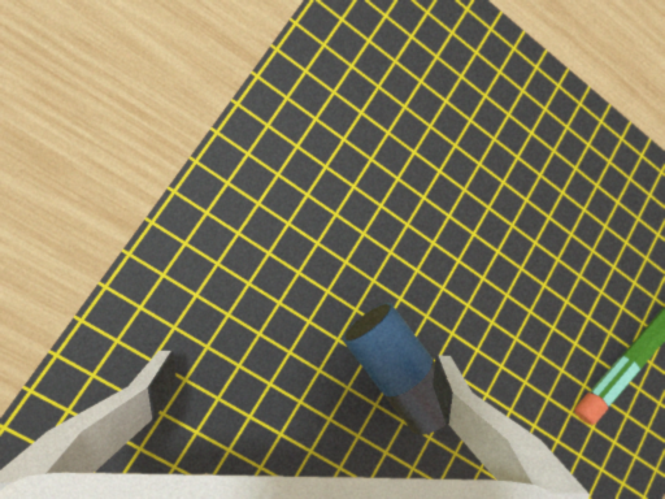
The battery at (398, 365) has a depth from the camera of 6.8 inches.
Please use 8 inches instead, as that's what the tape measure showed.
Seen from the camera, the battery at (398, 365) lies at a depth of 8 inches.
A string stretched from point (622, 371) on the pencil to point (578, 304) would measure 1.8 inches.
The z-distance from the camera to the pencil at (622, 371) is 10.1 inches.
